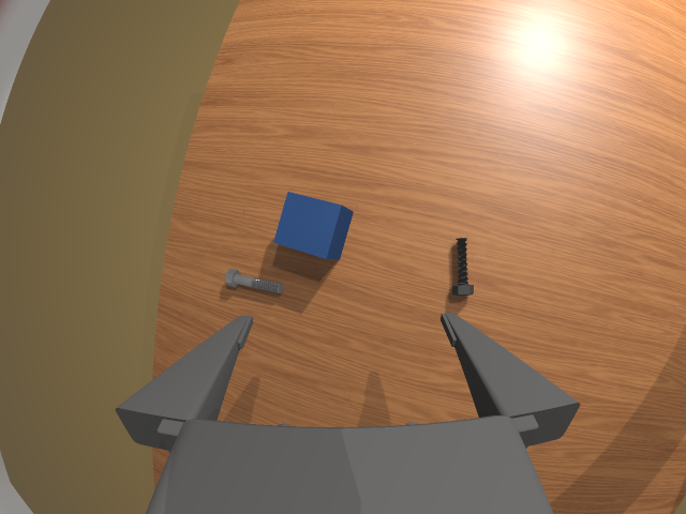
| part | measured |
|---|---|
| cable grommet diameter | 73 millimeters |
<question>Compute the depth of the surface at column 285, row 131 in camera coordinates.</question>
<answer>325 millimeters</answer>
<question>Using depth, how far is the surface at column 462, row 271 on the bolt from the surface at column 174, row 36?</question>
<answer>1982 millimeters</answer>
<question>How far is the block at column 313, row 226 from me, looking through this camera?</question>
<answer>274 millimeters</answer>
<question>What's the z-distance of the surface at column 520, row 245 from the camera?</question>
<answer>265 millimeters</answer>
